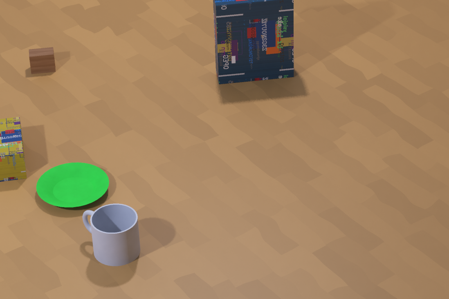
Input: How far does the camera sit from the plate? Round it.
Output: ~3.1 m
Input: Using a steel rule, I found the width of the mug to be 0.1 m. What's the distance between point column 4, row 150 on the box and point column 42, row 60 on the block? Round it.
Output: ~0.4 m
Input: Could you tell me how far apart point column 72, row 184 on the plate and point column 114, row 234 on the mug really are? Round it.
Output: ~0.3 m
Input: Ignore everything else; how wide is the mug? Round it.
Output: 0.1 m
